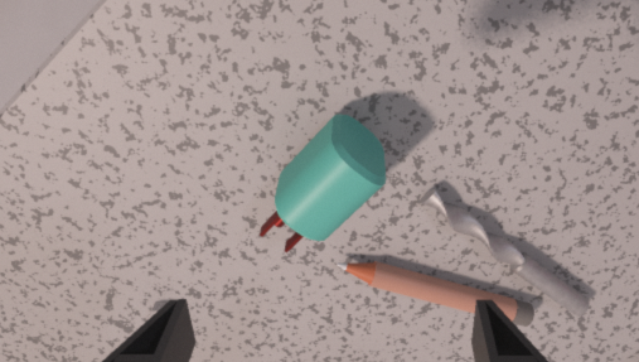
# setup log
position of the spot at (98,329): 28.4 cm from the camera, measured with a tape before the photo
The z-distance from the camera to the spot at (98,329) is 28.4 cm.
